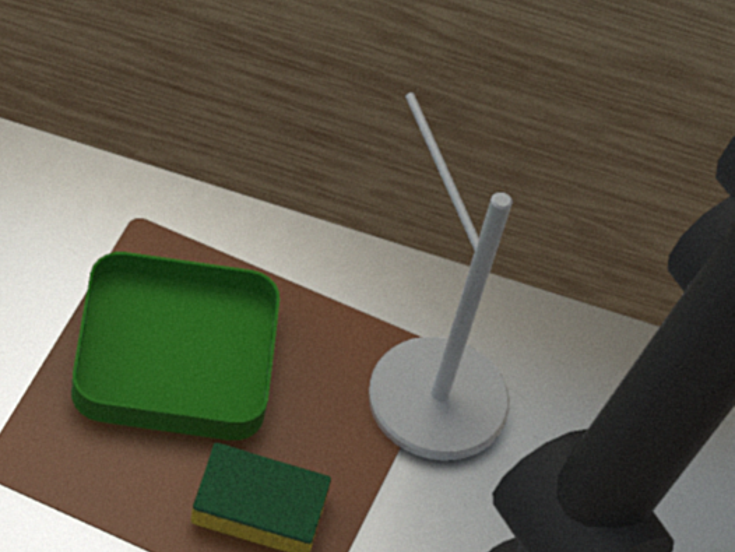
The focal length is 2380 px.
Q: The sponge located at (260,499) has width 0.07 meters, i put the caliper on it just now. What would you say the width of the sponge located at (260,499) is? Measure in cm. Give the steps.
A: True size ≈ 7.0 cm (as stated)
No estimate is needed, so the answer is 7.0 cm.
